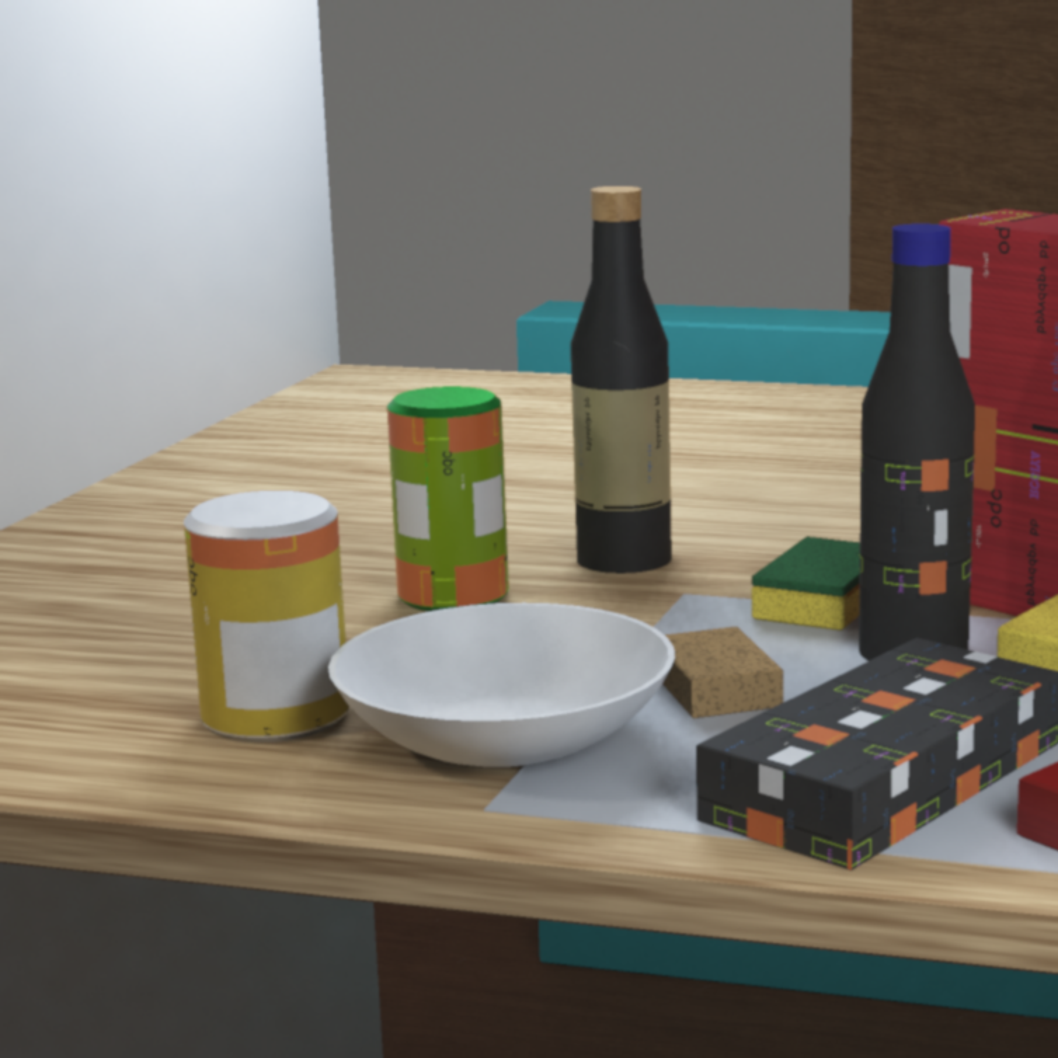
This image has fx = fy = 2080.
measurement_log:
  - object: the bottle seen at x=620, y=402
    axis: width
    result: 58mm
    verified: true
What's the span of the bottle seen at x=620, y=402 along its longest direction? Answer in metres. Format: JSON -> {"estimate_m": 0.232}
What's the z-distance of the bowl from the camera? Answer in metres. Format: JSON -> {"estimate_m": 1.064}
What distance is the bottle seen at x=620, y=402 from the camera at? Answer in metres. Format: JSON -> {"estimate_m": 1.239}
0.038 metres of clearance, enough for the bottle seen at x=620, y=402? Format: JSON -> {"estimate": false}
